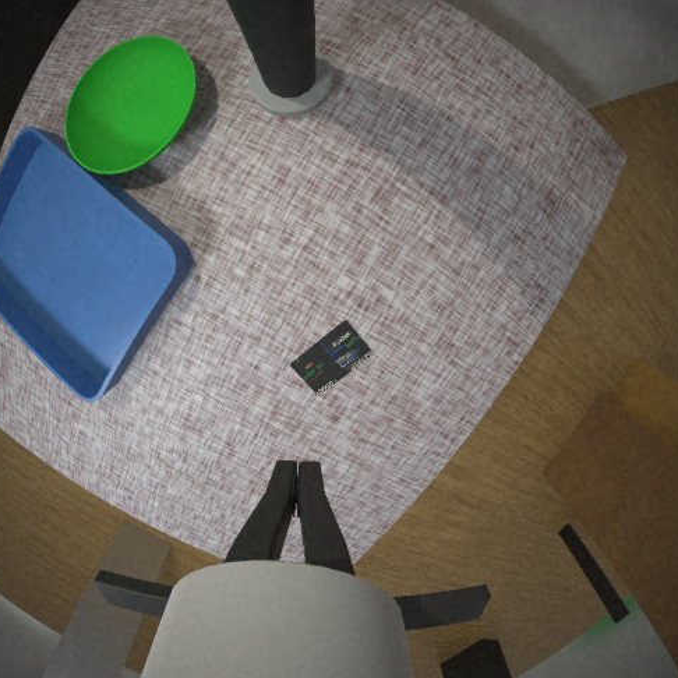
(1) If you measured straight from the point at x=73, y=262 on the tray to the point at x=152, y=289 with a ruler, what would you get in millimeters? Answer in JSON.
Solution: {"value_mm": 128}
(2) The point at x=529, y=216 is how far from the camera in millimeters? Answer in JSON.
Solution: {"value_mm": 376}
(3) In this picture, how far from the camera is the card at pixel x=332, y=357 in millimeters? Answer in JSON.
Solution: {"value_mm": 414}
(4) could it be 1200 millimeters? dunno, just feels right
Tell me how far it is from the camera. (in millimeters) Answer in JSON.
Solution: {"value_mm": 414}
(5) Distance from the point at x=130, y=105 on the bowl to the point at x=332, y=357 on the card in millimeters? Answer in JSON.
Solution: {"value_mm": 402}
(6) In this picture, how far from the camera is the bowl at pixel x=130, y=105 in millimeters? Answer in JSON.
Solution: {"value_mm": 308}
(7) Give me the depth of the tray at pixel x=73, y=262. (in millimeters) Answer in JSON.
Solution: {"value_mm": 358}
